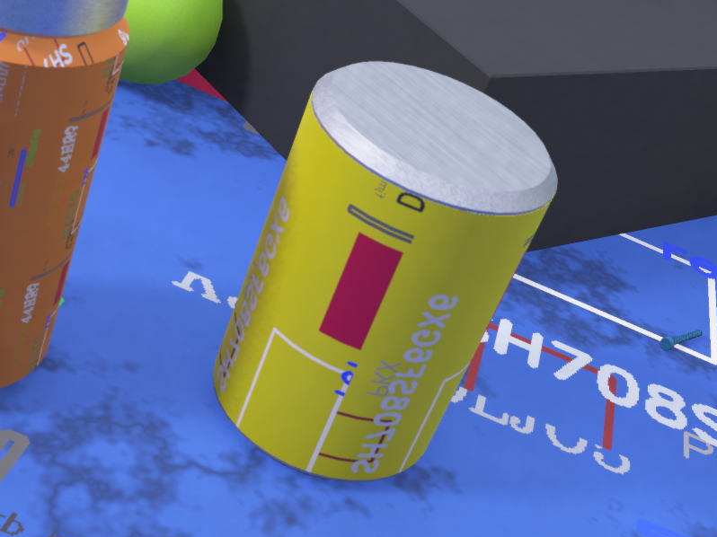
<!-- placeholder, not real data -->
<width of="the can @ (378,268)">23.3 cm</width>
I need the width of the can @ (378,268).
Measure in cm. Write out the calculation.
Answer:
Distance ≈ 35.5 cm
Endpoints: (266, 220), (485, 330)
Apparent size = √((485 − 266)² + (330 − 220)²) = 245 px
Focal length ≈ 1230 px
Actual size = distance × apparent size / focal length = 35.5 × 245 / 1230 = 7.1 cm
